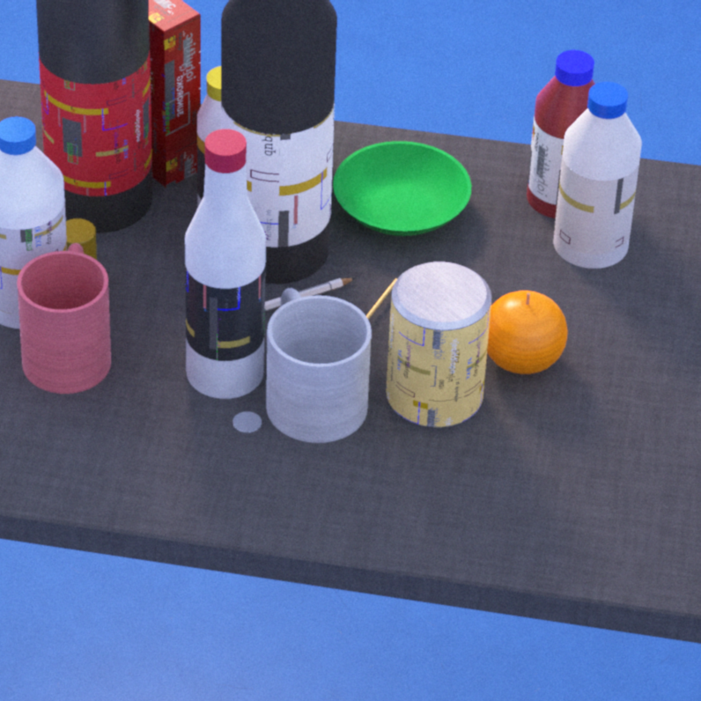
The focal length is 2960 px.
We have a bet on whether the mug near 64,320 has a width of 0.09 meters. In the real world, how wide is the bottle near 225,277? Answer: Just about 0.06 meters.
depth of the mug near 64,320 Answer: The camera is 2.23 meters from the mug near 64,320.
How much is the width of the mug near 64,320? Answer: Close to 0.07 meters.
